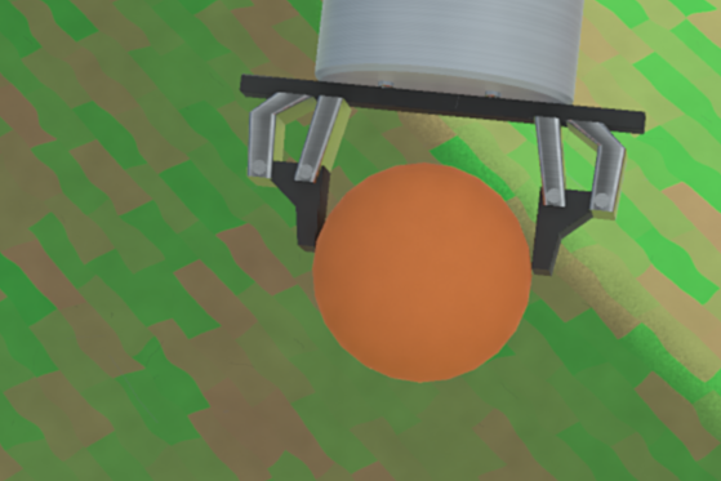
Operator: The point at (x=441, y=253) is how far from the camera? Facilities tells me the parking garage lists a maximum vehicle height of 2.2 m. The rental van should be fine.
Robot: 0.908 m.
